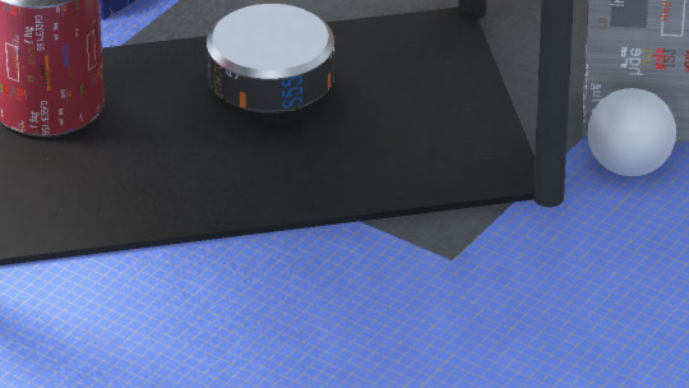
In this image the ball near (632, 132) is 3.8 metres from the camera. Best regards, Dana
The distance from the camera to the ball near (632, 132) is 3.8 metres.
